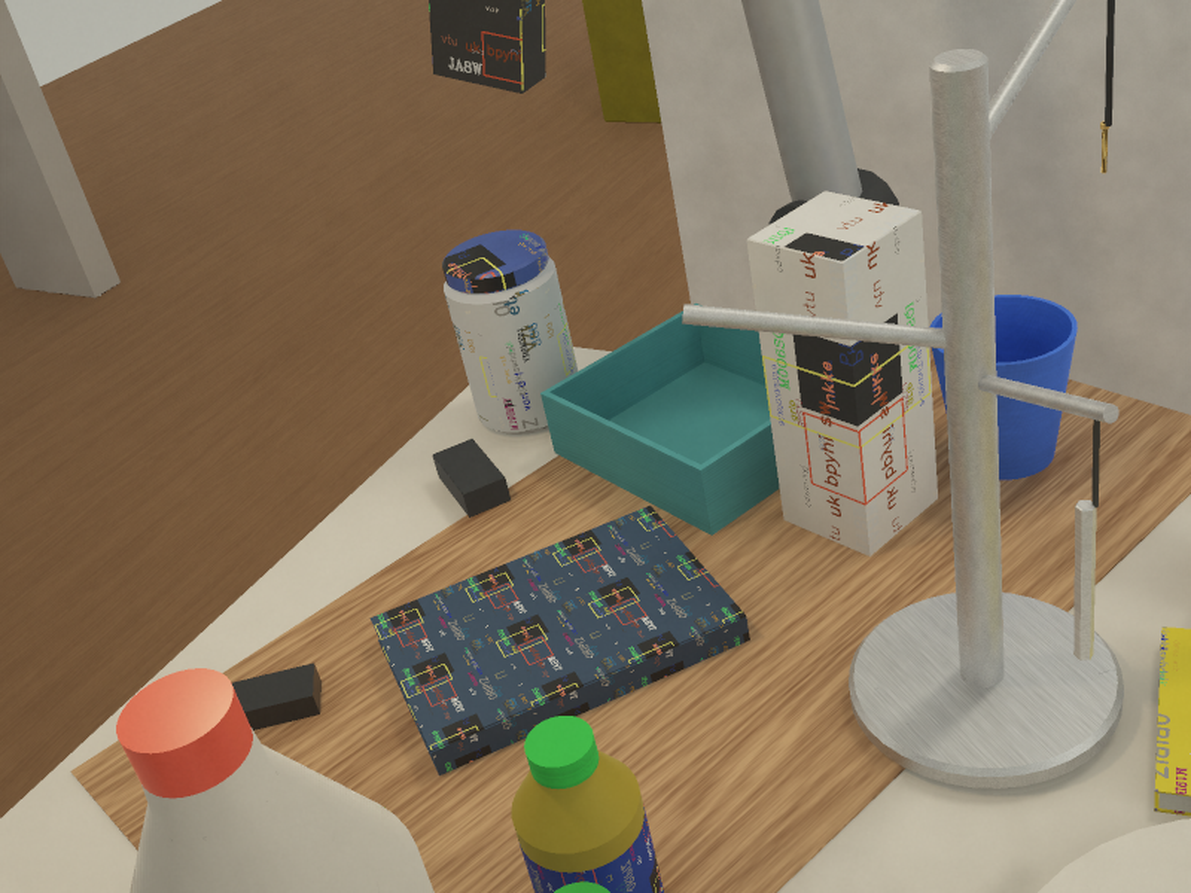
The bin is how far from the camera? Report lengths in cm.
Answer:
100.7 cm
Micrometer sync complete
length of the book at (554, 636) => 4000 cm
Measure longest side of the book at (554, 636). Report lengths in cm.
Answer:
4000 cm can't be right. It looks like about 19.4 cm.
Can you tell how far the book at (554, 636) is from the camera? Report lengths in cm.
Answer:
79.4 cm
